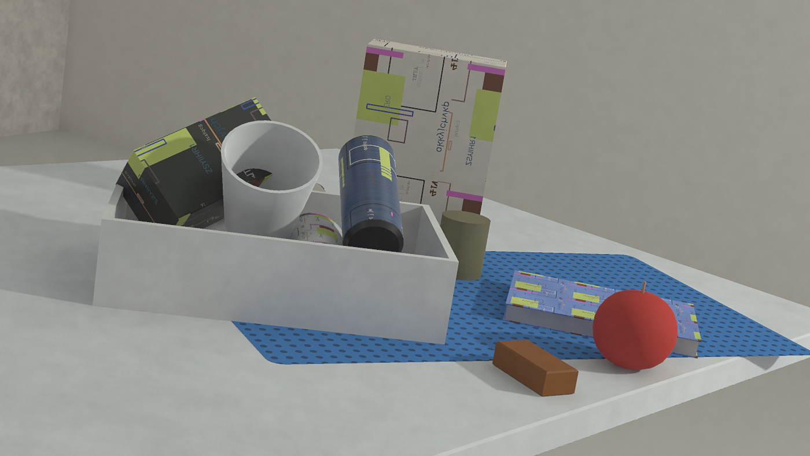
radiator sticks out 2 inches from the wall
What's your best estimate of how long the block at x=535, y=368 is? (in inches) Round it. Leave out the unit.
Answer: 3
